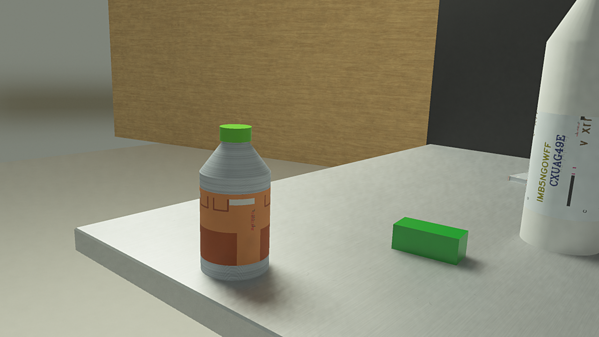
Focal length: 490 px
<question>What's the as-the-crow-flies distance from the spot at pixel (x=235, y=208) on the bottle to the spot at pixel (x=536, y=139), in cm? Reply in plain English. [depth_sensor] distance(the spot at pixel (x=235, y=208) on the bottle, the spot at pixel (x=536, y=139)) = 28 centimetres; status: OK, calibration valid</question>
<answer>As the crow flies, the spot at pixel (x=235, y=208) on the bottle to the spot at pixel (x=536, y=139) is 28 cm.</answer>
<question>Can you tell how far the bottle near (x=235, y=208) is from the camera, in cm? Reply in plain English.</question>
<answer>The distance between the lens and the bottle near (x=235, y=208) is 34.1 cm.</answer>
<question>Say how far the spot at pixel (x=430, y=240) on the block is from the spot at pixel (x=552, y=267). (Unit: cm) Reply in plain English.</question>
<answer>Going straight from the spot at pixel (x=430, y=240) on the block to the spot at pixel (x=552, y=267) covers 10 cm.</answer>
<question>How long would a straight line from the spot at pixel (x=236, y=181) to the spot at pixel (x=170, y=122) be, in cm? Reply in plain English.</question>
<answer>The straight-line distance between the spot at pixel (x=236, y=181) and the spot at pixel (x=170, y=122) is 405.4 cm.</answer>
